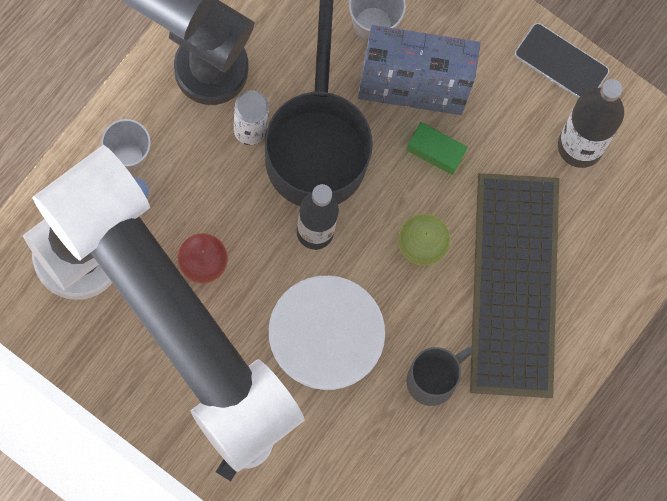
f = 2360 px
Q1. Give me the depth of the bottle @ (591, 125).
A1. 3.62 m

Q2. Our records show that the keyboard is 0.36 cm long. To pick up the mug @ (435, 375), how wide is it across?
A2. 0.08 m

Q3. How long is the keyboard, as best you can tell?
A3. I think there's been a mix-up: it looks like 0.36 m, not 0.36 cm.

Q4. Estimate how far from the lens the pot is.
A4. 3.82 m

